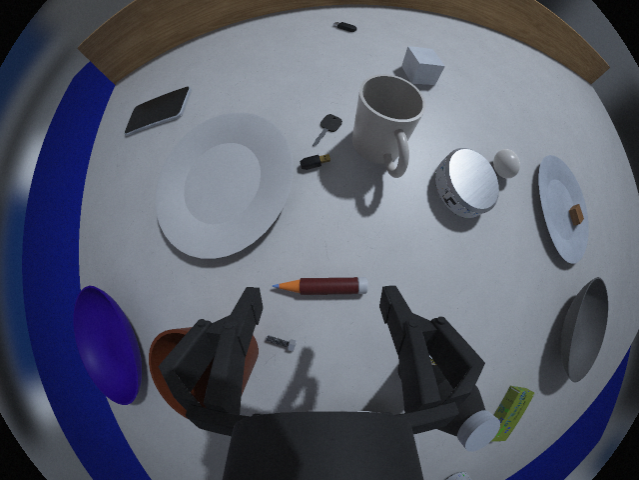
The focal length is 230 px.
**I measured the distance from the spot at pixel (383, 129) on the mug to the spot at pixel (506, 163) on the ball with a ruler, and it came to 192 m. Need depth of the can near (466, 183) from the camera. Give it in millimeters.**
215 millimeters

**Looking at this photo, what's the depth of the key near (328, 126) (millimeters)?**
265 millimeters

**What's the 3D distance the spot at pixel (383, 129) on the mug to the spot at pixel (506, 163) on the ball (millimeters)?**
It looks closer to 192 millimeters, so I'd double-check that 192 m.

